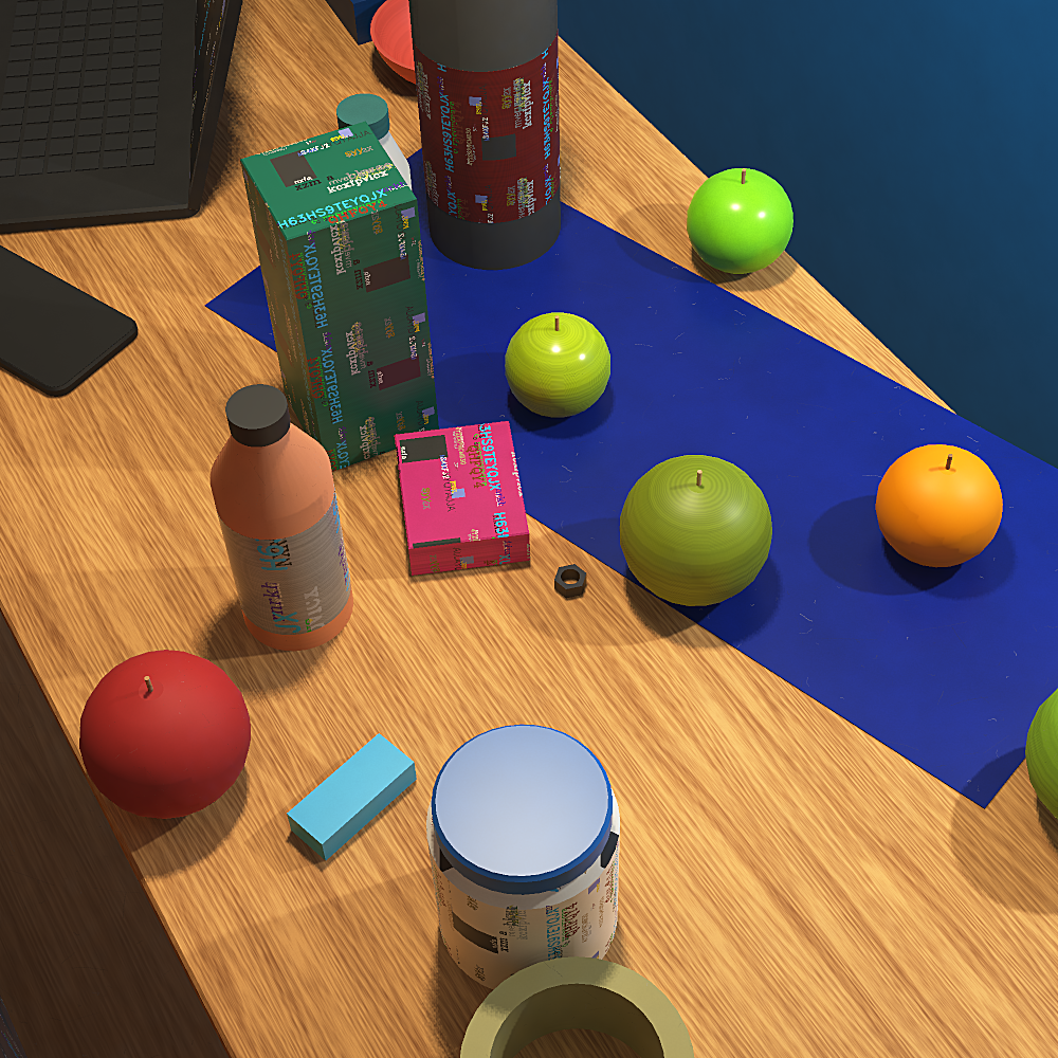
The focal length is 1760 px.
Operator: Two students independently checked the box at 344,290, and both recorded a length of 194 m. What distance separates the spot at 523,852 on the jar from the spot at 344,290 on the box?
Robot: I get 341 millimetres.
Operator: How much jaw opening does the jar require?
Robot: It measures about 83 millimetres.
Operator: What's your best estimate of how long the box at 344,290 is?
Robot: About 194 millimetres, going by the photo. Is 194 m a typo?
